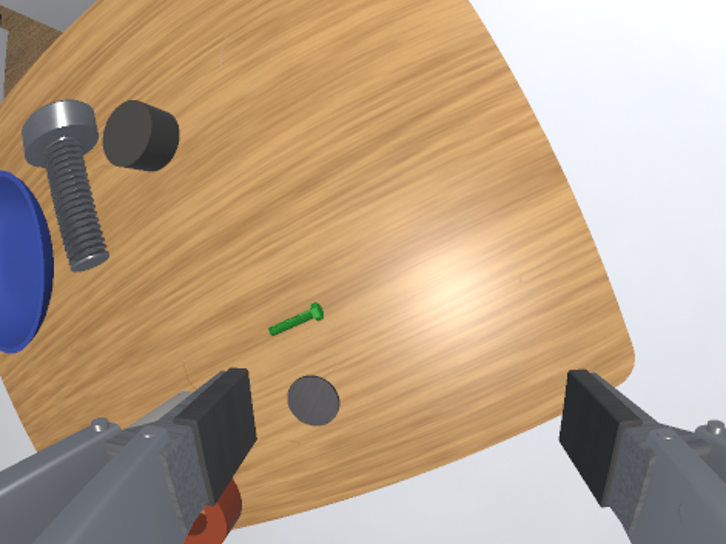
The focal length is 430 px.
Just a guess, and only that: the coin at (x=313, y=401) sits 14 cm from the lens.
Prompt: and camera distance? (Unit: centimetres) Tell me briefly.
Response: Approximately 16.8 cm.

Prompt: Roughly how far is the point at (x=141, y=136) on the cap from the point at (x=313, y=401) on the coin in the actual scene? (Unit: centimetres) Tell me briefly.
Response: Looks like 12.7 cm.

